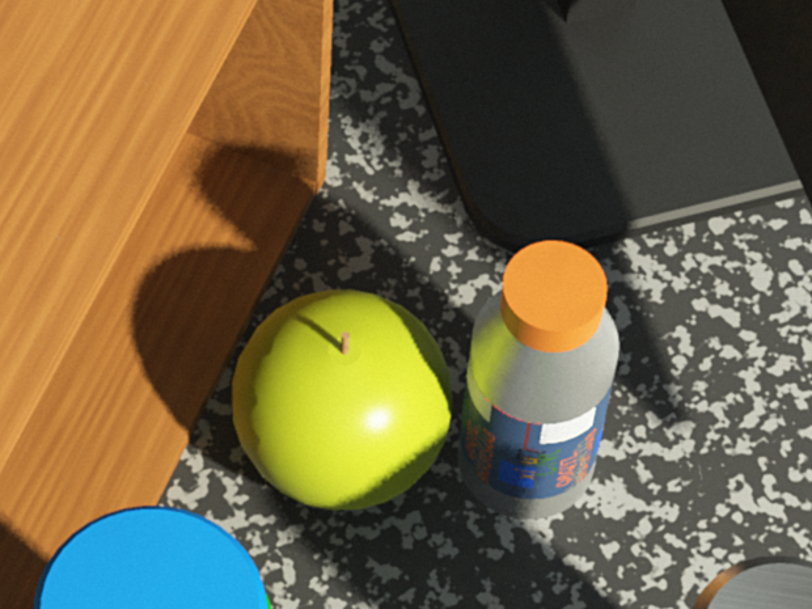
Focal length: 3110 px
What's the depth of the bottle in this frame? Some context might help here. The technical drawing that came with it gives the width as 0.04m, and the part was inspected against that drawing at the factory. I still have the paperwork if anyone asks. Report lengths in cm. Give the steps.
Physical size = 4.0 cm (as stated)
Endpoints: (468, 370), (611, 390)
Size in the image = sqrt((611 - 468)^2 + (390 - 370)^2) = 144 px
Depth = focal length * physical size / size in the image = 3110 * 4.0 / 144 = 86.4 cm
